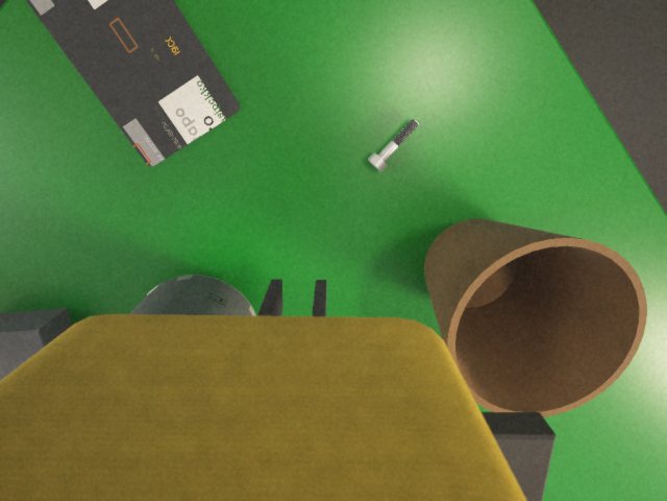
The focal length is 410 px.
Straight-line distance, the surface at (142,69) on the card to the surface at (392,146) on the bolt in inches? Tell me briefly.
approx 4.7 inches
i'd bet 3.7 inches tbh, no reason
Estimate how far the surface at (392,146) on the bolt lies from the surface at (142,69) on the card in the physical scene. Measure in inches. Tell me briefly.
roughly 4.7 inches
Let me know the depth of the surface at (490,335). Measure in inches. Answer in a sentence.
That's 8.2 inches.
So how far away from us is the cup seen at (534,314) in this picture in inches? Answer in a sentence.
I'd say 8 inches.
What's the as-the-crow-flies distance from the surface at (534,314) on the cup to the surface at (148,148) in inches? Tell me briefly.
Estimated: 8.1 inches.
